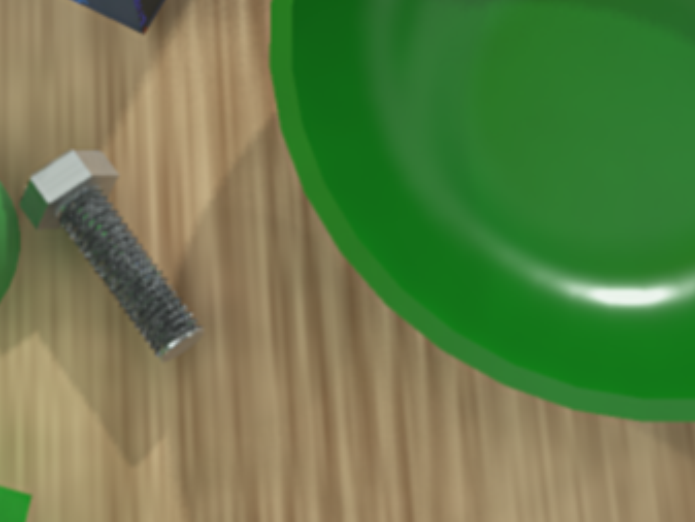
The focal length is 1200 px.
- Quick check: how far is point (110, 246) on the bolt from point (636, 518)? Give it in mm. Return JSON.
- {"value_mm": 87}
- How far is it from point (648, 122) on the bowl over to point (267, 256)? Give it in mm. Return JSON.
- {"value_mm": 64}
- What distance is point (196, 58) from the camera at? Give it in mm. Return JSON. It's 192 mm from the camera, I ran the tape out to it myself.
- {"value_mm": 192}
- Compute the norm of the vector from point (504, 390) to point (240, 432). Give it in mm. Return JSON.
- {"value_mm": 40}
